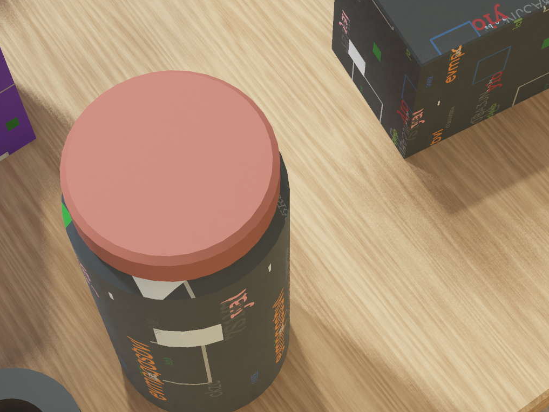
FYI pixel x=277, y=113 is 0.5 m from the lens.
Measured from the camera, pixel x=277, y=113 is 0.5 m away.
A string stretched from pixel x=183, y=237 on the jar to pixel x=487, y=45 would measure 0.17 m.
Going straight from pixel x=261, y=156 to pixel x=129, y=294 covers 0.05 m.
